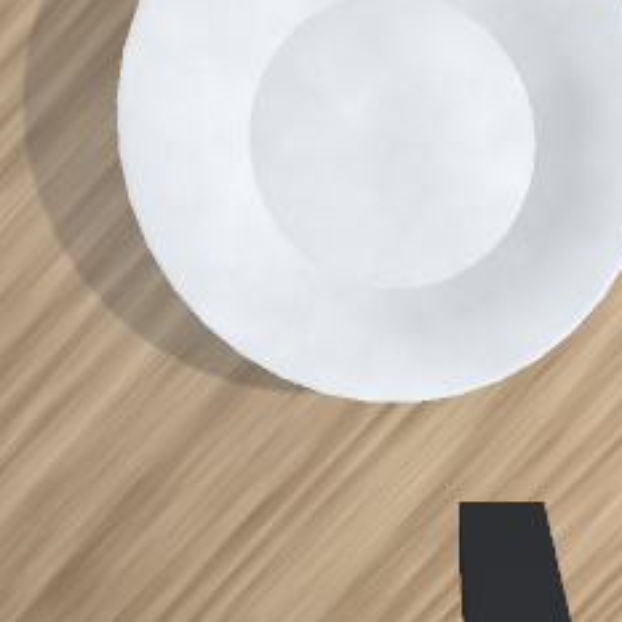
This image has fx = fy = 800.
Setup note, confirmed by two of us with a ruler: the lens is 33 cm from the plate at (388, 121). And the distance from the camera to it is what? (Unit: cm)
33 cm
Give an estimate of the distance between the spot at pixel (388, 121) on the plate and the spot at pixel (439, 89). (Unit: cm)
2.4 cm
